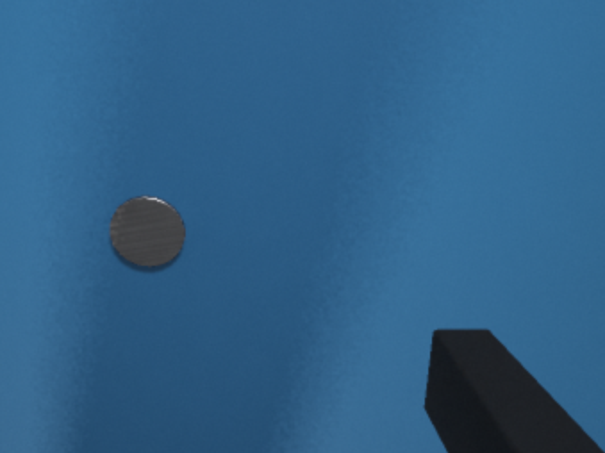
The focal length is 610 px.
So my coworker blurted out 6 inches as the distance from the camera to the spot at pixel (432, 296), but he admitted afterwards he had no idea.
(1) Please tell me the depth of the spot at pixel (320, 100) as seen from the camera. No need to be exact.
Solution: Along the camera's viewing axis, the spot at pixel (320, 100) is 7 inches out.
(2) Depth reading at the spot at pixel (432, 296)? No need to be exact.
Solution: Seen from the camera, the spot at pixel (432, 296) lies at a depth of 8 inches.
